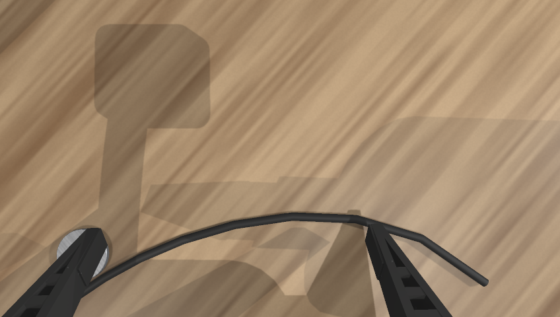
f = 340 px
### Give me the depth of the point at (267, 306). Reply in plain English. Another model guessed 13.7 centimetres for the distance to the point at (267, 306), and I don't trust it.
I'd say 13.1 centimetres.

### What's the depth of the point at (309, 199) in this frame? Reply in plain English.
Close to 13.3 centimetres.

